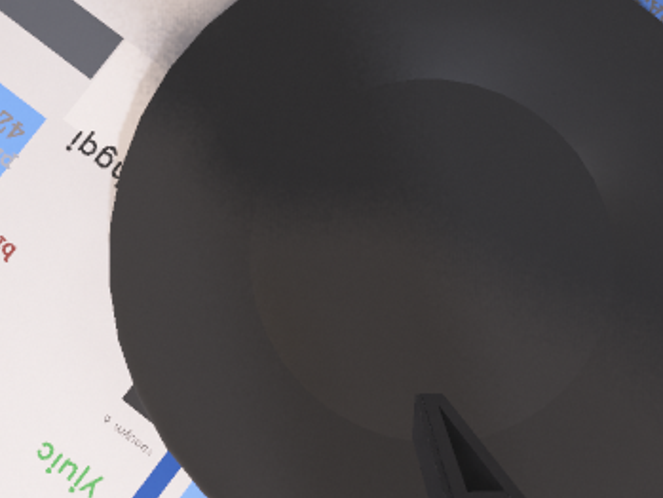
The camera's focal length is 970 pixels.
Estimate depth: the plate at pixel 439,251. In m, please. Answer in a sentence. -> I'd estimate 0.34 metres.
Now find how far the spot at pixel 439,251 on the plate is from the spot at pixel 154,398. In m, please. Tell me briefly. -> Around 0.11 metres.
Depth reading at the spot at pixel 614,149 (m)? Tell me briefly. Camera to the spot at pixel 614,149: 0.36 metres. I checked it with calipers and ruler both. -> 0.36 metres from the camera.
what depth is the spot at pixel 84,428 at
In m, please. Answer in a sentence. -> The camera is 0.34 metres from the spot at pixel 84,428.
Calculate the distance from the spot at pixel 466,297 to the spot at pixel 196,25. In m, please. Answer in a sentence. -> It comes to 0.14 metres.
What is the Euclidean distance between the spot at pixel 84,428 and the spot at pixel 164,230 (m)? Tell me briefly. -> 0.08 metres
